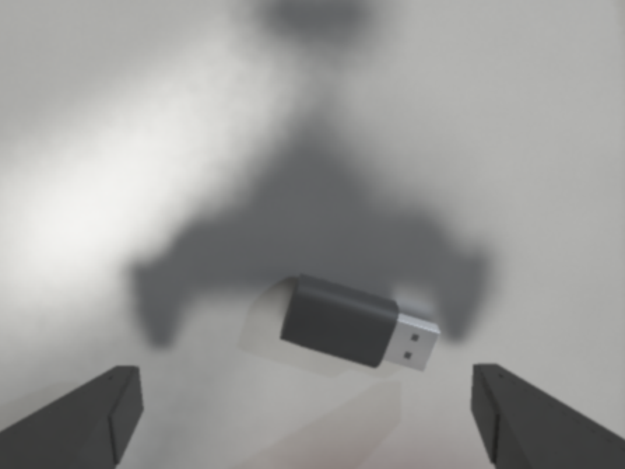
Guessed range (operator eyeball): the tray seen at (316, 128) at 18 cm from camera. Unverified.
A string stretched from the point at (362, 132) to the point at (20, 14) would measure 8.5 cm.
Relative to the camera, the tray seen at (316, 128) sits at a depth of 15.2 cm.
